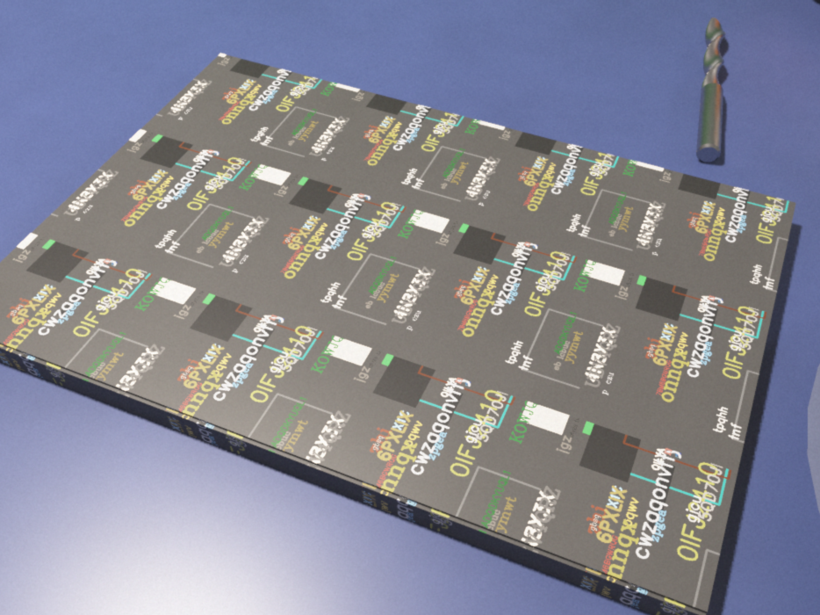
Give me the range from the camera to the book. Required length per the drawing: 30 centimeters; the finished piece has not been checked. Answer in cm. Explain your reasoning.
Physical size ≈ 23.2 cm
Edge pixels: (100, 167), (749, 418)
Size in the image = √((749 - 100)² + (418 - 167)²) = 696 px
Focal length ≈ 830 px
Depth = focal length · physical size / size in the image = 830 · 23.2 / 696 = 27.7 cm
